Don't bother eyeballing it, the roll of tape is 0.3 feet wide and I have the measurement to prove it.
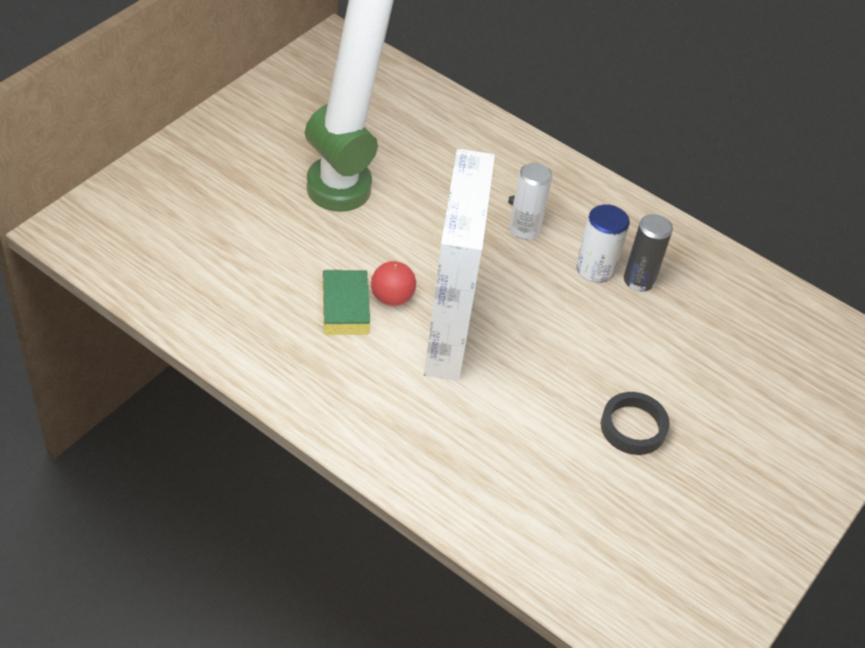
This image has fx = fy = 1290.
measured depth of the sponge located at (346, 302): 6.2 feet
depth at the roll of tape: 5.8 feet
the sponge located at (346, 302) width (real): 0.2 feet
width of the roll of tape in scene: 0.3 feet
